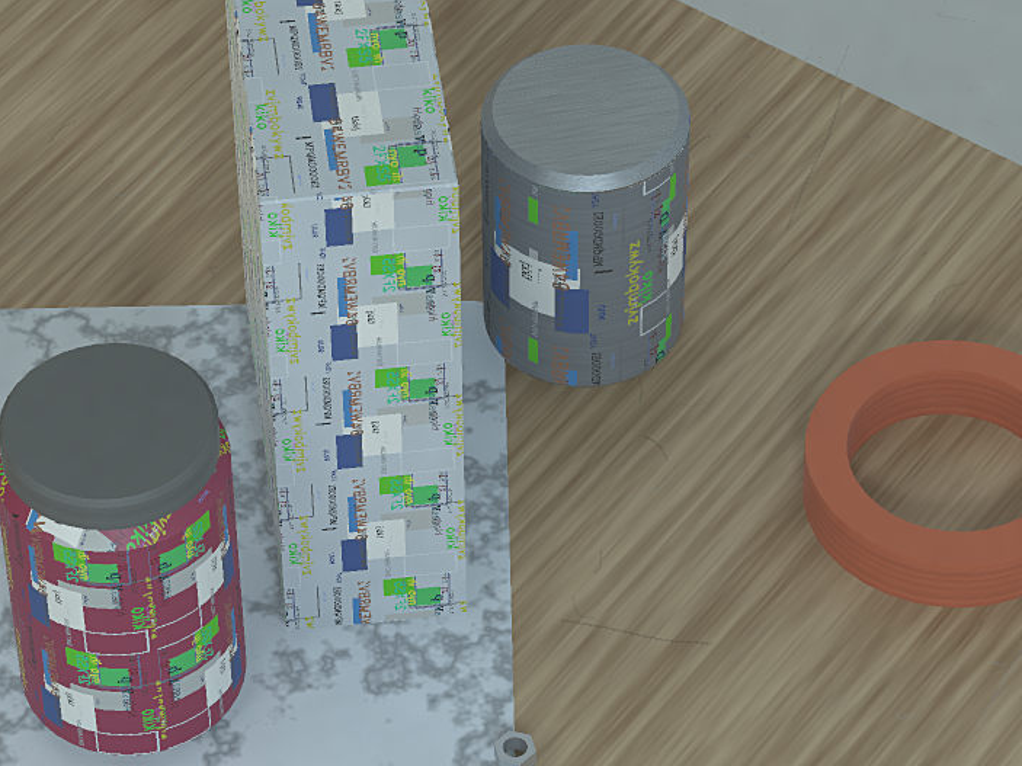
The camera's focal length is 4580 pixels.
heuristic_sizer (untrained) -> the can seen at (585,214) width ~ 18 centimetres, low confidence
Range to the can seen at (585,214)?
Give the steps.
Physical size ≈ 7.3 cm
Edge pixels: (483, 215), (686, 215)
Apparent size = 686 - 483 = 203 px
Depth = focal length · physical size / apparent size = 4580 · 7.3 / 203 = 164.7 cm
